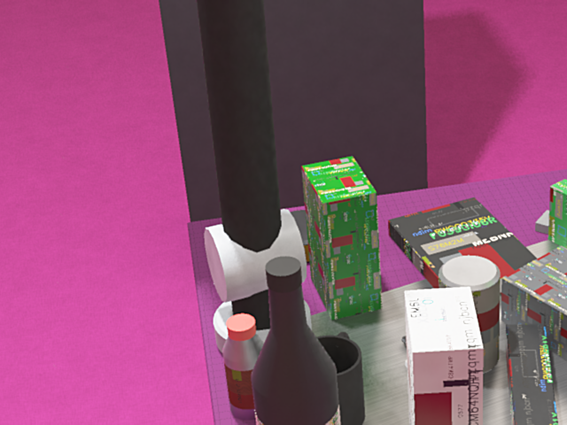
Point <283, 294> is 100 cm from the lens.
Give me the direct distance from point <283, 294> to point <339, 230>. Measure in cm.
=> 38.5
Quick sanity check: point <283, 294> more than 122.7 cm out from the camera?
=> No.
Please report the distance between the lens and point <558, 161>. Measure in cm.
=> 332
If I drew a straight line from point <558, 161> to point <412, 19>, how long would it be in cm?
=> 83.1
